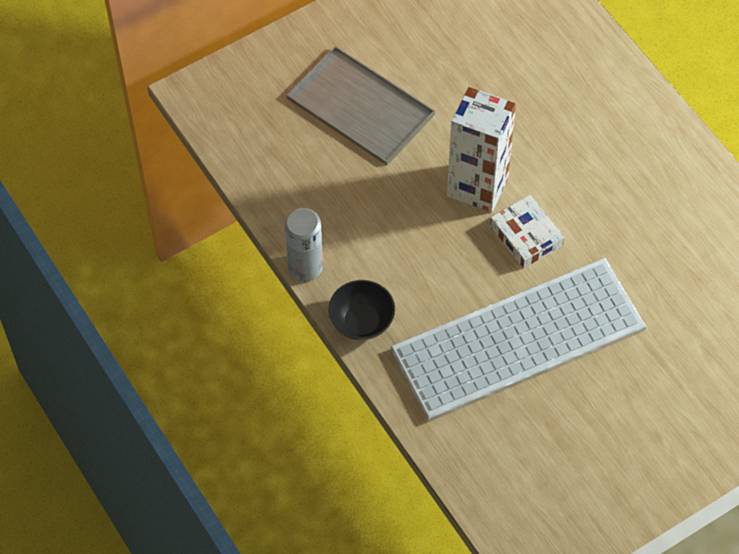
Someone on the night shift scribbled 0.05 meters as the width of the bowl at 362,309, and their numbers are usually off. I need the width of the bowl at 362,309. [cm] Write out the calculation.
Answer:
Depth ~ 291.8 cm
Opposite edges: (339, 331), (384, 287)
Span in pixels = sqrt((384 - 339)**2 + (331 - 287)**2) = 63 px
Focal length ~ 1960 px
Actual span = depth * span in pixels / focal length = 291.8 * 63 / 1960 = 9.4 cm
